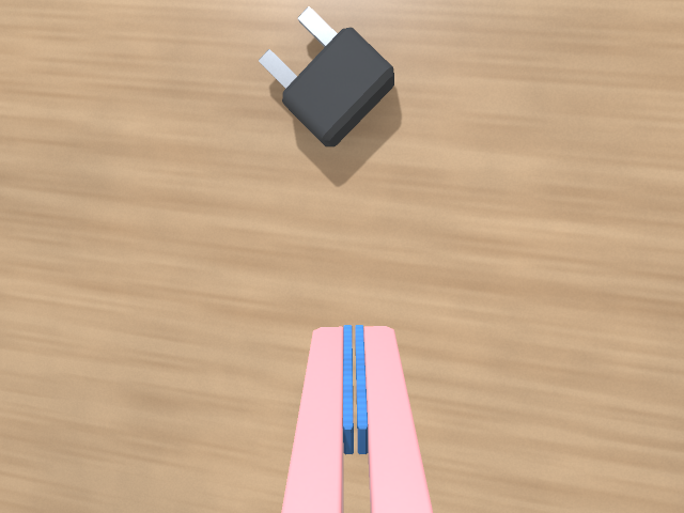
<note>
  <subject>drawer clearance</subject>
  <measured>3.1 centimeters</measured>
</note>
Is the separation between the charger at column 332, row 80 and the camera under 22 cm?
Yep.
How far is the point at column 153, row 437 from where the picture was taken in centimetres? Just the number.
21.2
